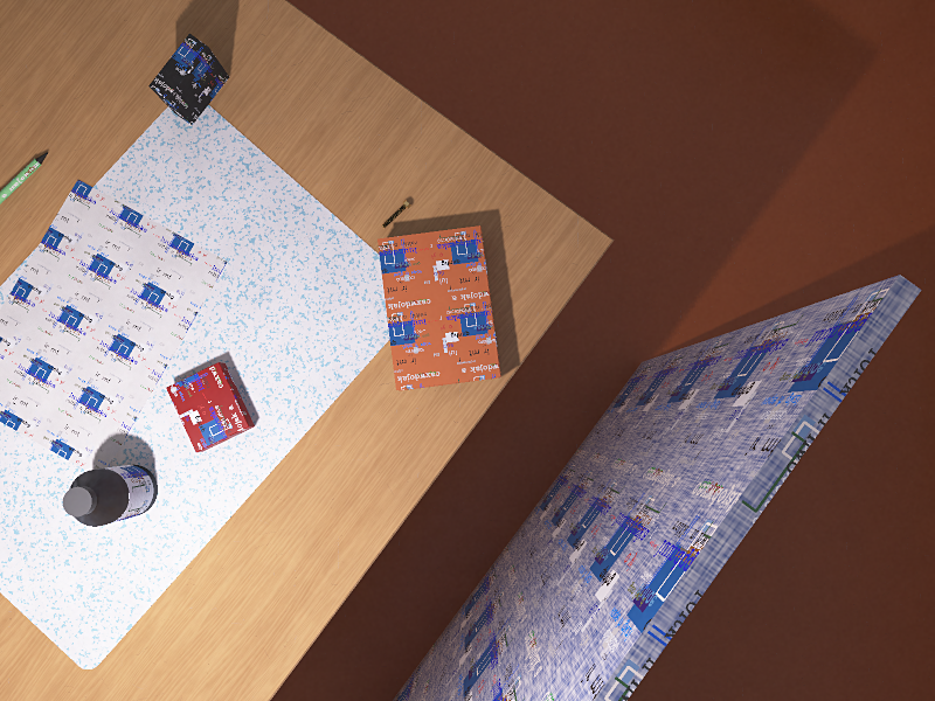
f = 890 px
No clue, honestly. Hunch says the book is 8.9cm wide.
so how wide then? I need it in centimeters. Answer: 12.1
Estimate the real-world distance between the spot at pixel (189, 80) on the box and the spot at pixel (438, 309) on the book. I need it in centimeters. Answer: 38.4
